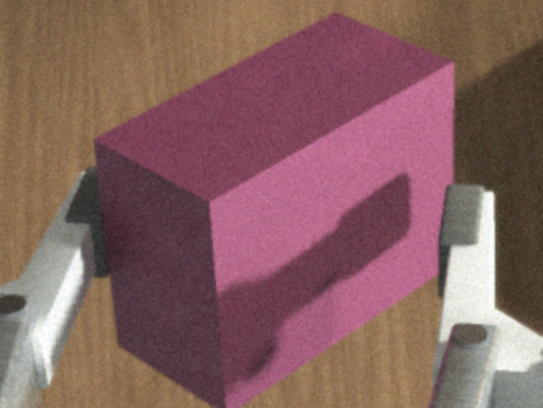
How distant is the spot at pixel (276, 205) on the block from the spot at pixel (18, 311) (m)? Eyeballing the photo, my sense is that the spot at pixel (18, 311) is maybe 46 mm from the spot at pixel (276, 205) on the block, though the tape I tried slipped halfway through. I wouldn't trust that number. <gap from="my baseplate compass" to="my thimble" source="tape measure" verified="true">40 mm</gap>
0.041
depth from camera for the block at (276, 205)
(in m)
0.269
